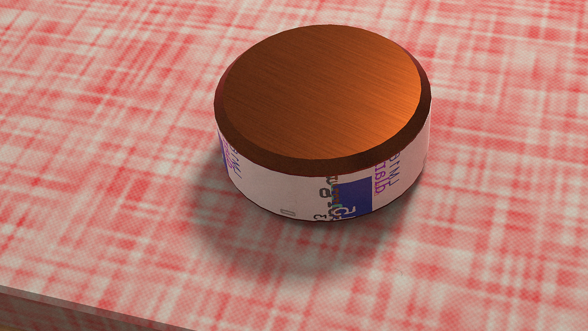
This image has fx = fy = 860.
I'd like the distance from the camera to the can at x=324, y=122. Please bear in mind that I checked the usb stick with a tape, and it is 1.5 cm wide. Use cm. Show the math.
True span ~ 8.1 cm
Edge pixels: (216, 123), (429, 123)
Span in pixels = 429 - 216 = 213 px
Distance = focal length * true span / span in pixels = 860 * 8.1 / 213 = 32.7 cm
